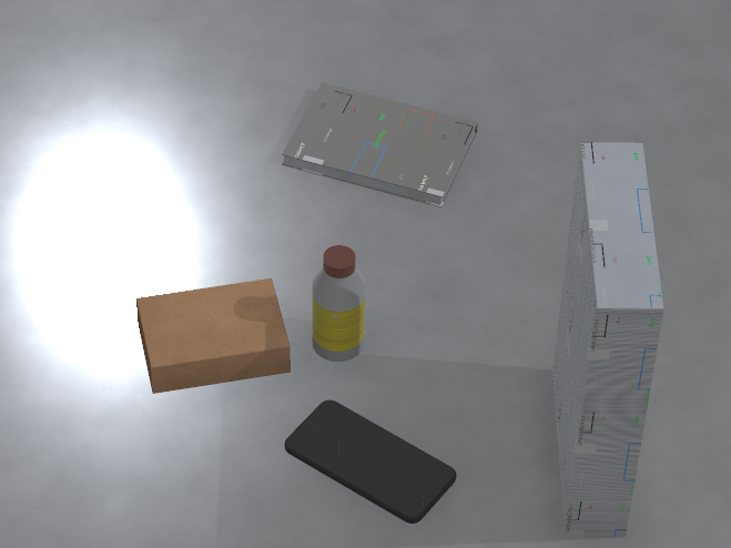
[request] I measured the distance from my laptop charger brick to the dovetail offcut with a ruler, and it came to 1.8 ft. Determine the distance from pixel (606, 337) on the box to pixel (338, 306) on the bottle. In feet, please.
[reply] 1.2 ft
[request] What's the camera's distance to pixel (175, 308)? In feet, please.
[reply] 7.2 ft
